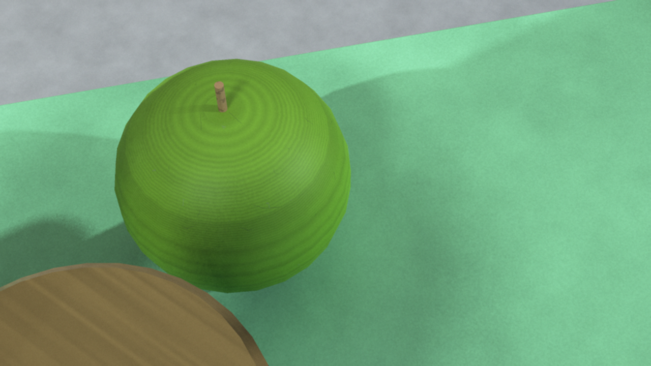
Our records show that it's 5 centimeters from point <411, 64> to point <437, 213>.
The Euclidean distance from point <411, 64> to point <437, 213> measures 5 centimeters.
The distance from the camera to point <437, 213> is 24.1 centimeters.
